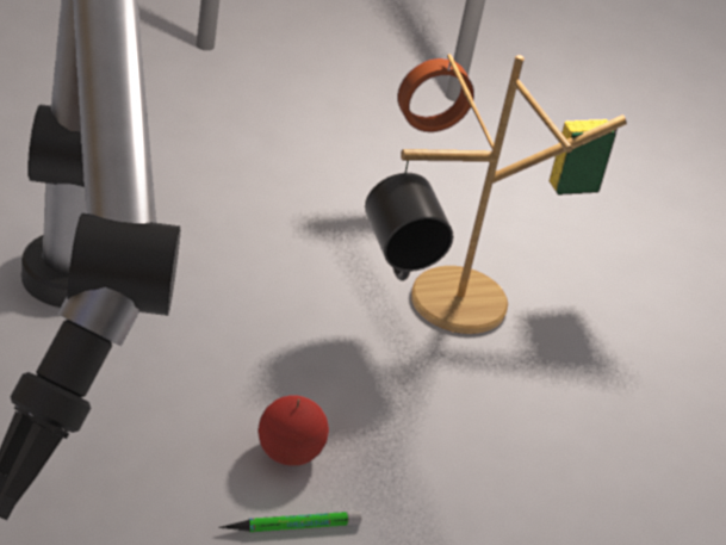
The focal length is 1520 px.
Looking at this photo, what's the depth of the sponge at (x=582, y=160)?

Approx. 1.8 m

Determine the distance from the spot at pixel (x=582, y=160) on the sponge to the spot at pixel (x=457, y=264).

Approx. 0.24 m

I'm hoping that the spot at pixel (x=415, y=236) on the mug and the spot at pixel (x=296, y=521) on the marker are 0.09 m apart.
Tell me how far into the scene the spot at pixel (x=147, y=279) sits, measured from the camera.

Approx. 1.41 m

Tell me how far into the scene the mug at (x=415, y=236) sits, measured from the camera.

Approx. 1.77 m

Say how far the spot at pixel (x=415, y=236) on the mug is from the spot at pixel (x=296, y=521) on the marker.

Approx. 0.38 m

